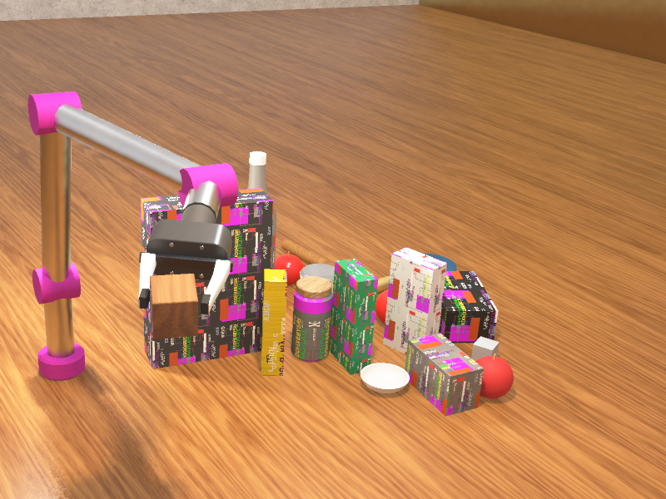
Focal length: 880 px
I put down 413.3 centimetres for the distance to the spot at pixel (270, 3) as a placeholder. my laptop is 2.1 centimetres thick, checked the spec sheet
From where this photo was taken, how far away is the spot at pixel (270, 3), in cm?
507.8
